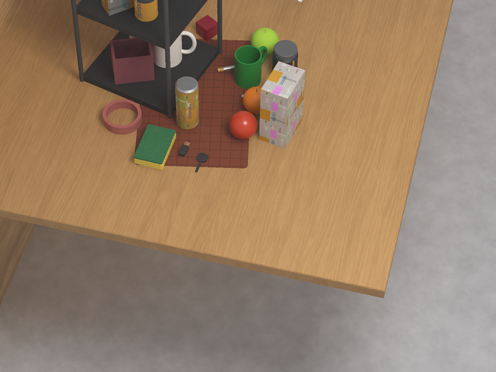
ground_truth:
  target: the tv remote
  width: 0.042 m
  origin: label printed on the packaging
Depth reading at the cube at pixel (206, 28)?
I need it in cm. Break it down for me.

Real size ~ 5.5 cm
Endpoints: (198, 33), (216, 21)
Apparent size = sqrt((216 - 198)**2 + (33 - 21)**2) = 22 px
Focal length ~ 1440 px
Distance from the camera = focal length * real size / apparent size = 1440 * 5.5 / 22 = 360.0 cm
